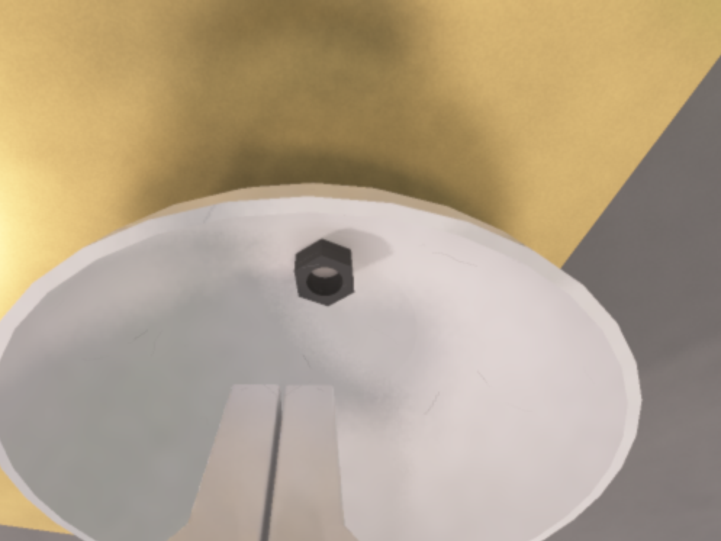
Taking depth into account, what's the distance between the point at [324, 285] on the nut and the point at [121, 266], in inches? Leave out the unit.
2.2
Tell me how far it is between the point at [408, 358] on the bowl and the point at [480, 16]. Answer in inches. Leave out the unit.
4.2
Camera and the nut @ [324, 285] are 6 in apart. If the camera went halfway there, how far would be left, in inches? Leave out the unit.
3
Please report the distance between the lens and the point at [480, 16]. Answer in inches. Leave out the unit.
4.7
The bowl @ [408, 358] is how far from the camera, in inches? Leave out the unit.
7.1
